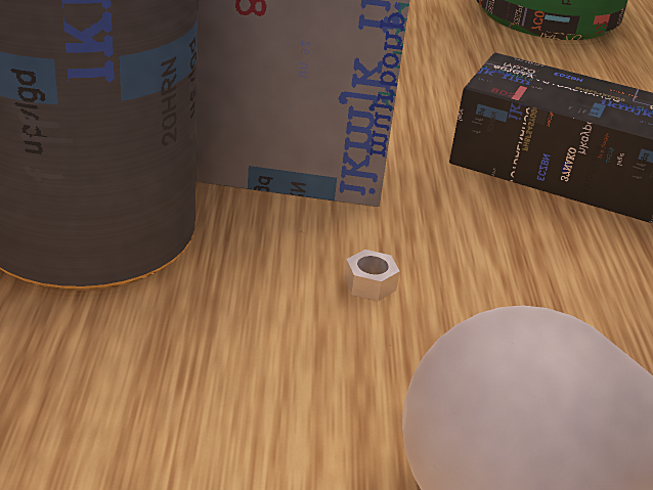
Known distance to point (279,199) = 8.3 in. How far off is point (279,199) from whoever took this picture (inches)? 8.3 in
